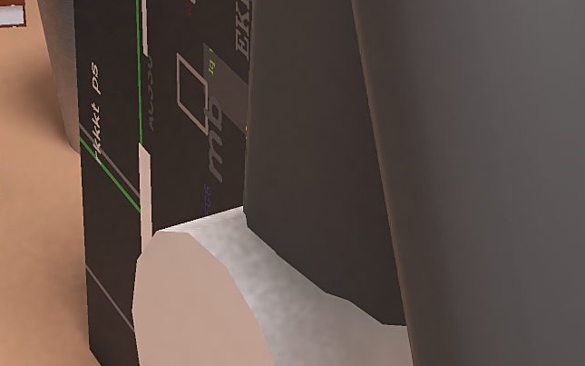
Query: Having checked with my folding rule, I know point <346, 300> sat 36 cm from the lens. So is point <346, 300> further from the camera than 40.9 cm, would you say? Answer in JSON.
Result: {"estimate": false}
